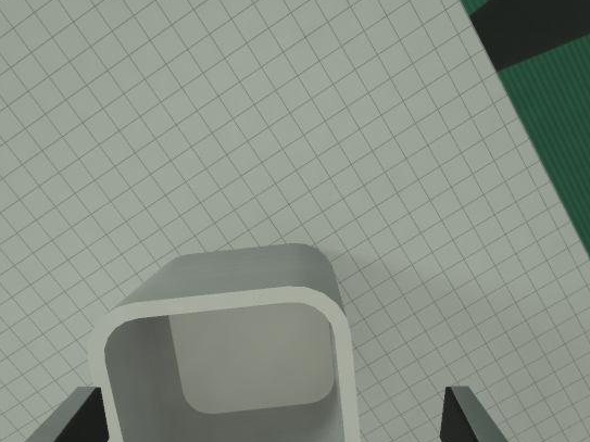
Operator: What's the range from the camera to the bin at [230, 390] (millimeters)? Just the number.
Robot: 282
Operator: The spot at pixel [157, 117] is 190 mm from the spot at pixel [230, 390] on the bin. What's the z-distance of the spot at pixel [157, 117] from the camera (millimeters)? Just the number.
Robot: 254
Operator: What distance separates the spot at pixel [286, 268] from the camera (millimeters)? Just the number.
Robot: 208
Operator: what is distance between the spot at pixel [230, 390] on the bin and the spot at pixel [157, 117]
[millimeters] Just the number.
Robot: 190
